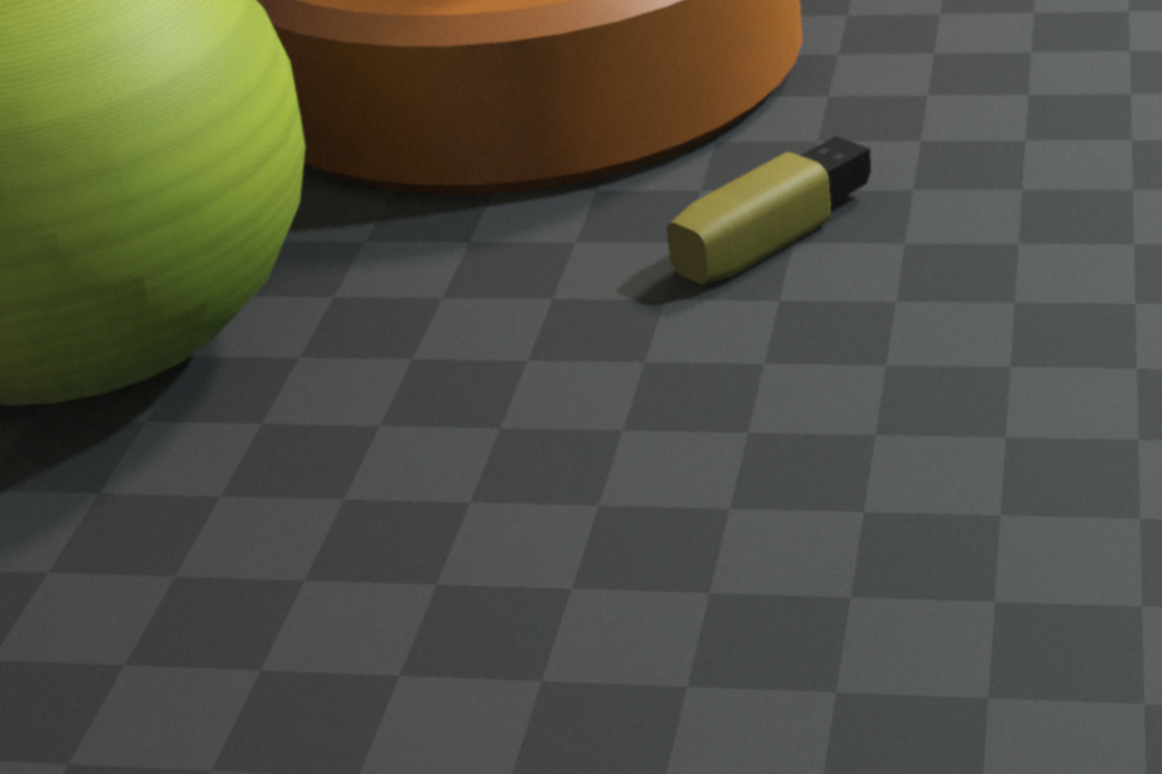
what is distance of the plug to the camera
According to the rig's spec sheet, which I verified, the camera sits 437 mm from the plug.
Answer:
Depth: 437 mm.
